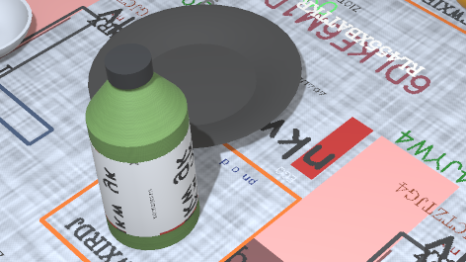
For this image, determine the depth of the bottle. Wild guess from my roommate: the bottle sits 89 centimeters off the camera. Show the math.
Physical size ≈ 6.5 cm
Edge pixels: (93, 153), (191, 139)
Size in pixels = √((191 - 93)² + (153 - 139)²) = 99 px
Focal length ≈ 1070 px
Depth = focal length · physical size / size in pixels = 1070 · 6.5 / 99 = 70.3 cm
